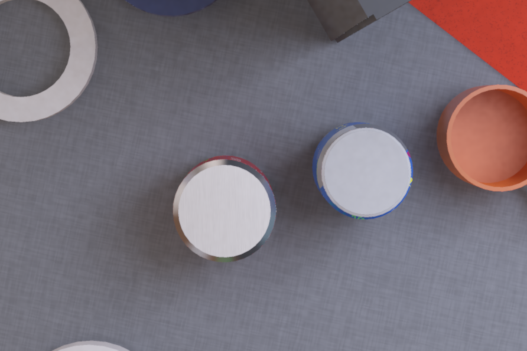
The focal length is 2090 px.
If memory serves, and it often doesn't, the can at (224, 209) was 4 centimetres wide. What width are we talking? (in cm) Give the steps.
Distance from the camera ~ 149.6 cm
Endpoints: (187, 246), (262, 172)
Size in pixels = sqrt((262 - 187)**2 + (246 - 172)**2) = 105 px
Actual size = distance from the camera * size in pixels / focal length = 149.6 * 105 / 2090 = 7.5 cm
